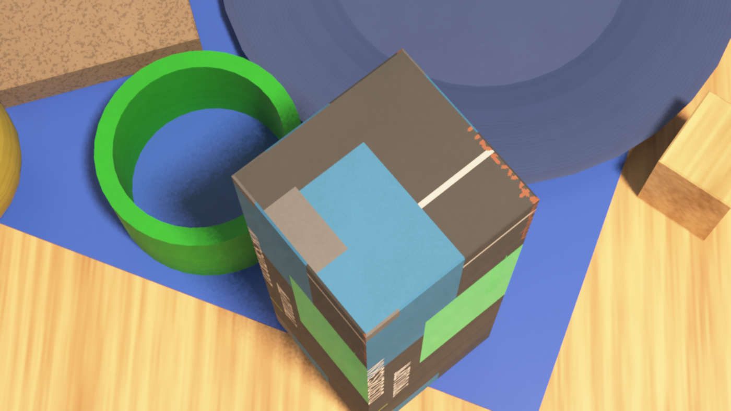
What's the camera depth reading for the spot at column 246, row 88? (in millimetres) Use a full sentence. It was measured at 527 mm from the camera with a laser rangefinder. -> The spot at column 246, row 88 has a depth from the camera of 527 mm.
